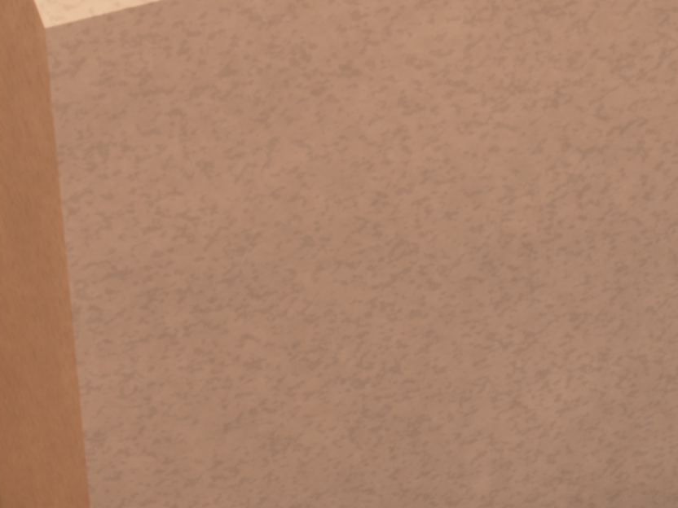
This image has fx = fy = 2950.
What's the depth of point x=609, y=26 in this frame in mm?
320 millimetres.

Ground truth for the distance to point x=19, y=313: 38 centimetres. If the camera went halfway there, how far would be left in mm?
190 millimetres.

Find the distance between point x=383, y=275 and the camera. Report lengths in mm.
340 millimetres.

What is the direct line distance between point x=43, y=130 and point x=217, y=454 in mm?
63 millimetres.

